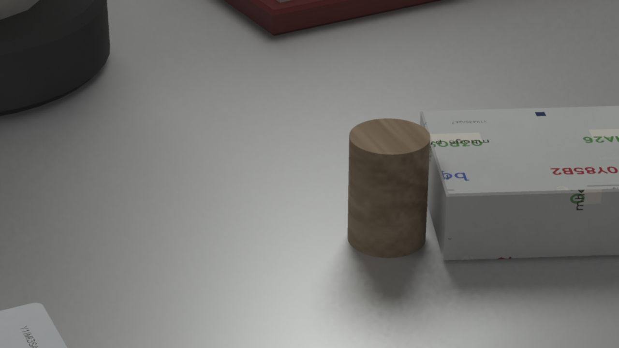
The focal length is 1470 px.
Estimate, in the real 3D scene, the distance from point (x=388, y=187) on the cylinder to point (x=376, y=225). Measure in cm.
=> 1.7 cm
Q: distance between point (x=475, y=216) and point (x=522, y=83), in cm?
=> 16.7 cm
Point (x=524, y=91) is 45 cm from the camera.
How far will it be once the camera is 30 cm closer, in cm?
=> 15 cm
